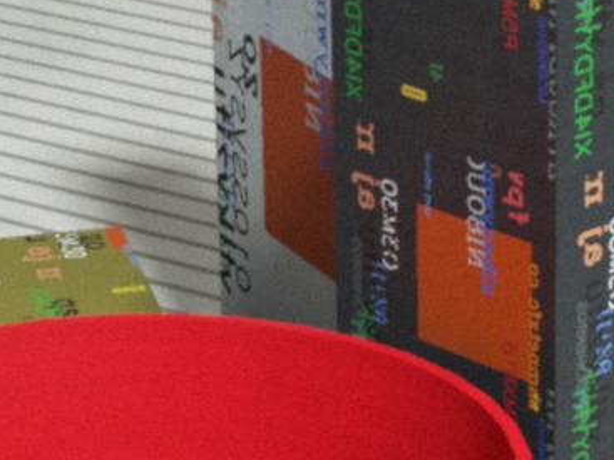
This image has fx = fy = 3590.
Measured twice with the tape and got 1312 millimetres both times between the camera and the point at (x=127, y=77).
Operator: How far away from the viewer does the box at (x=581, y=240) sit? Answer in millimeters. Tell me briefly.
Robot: The box at (x=581, y=240) has a depth from the camera of 786 millimetres.
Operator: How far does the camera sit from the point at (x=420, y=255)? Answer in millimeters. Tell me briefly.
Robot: The z-distance from the camera to the point at (x=420, y=255) is 816 millimetres.
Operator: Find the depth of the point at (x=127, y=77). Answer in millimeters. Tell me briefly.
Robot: The depth of the point at (x=127, y=77) is 1312 millimetres.
